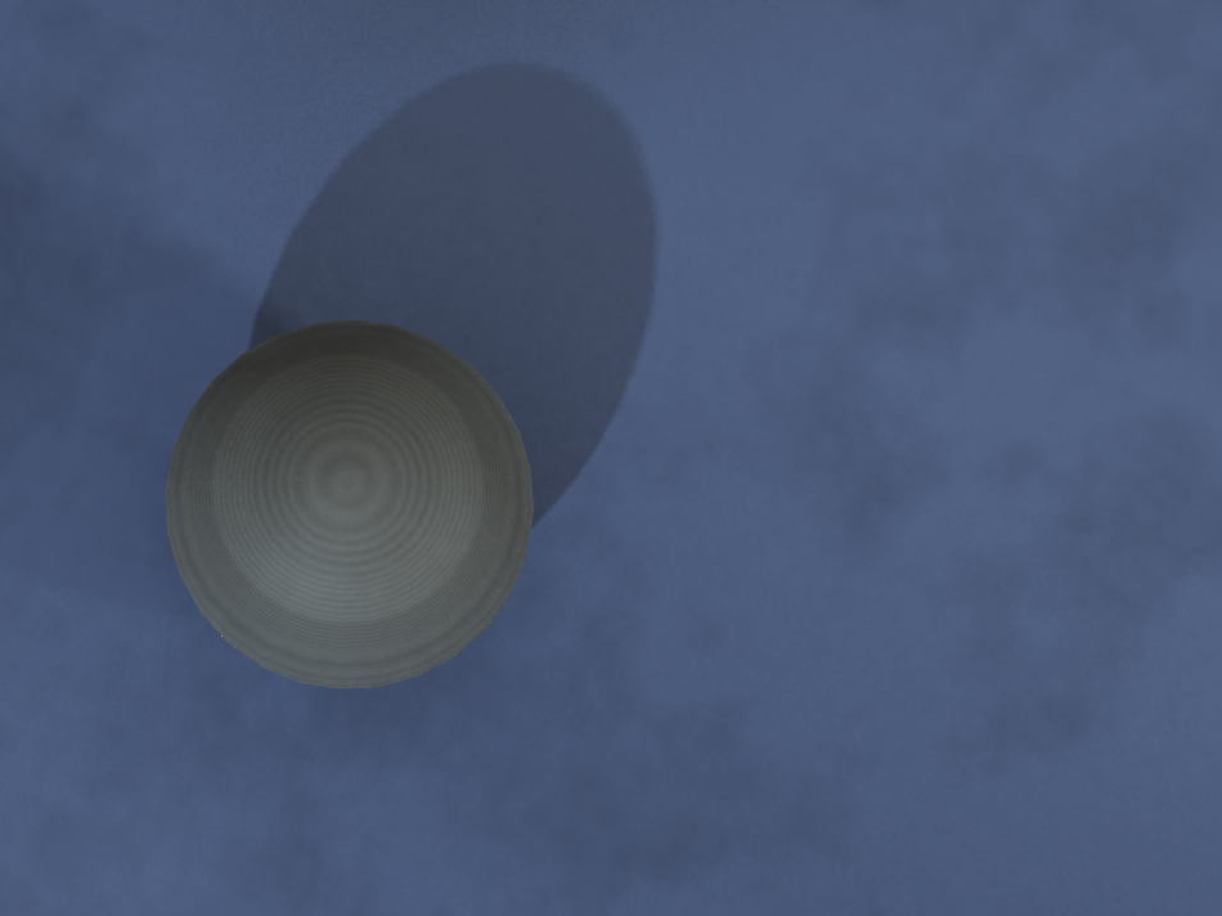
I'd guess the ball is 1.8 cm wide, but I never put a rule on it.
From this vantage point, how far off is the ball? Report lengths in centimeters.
The camera depth at the ball is 56.5 cm.
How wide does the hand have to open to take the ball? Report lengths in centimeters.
The physical width of the ball comes out to 5.3 cm.
